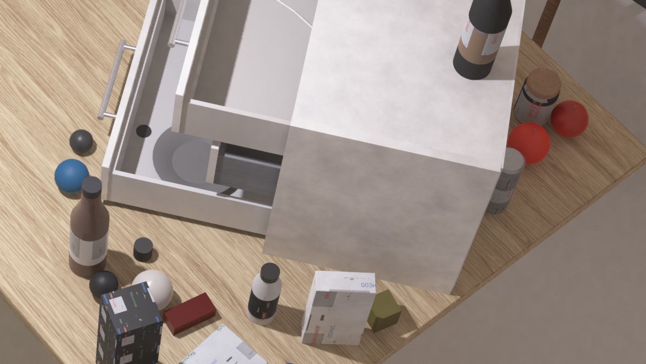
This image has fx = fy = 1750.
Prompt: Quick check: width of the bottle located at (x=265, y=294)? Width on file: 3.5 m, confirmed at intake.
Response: 3.5 m can't be right. It looks like about 0.04 m.

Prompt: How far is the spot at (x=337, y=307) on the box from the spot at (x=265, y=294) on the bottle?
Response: 0.12 m

